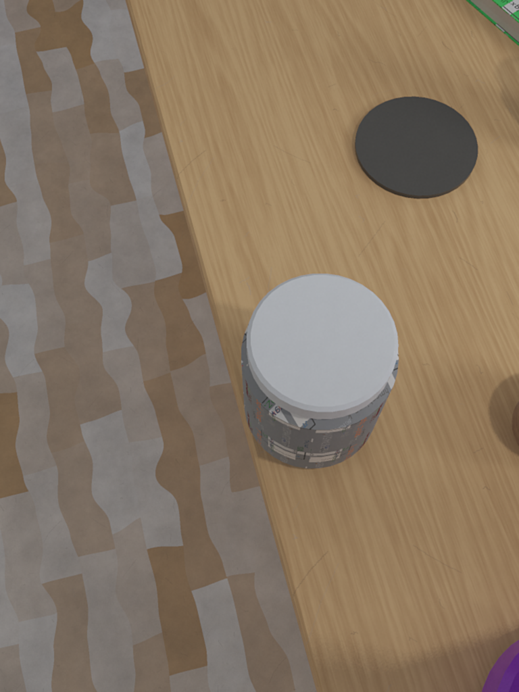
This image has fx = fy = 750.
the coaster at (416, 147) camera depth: 52.9 cm
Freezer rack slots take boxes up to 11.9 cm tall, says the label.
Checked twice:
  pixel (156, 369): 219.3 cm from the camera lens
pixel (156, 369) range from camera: 219.3 cm
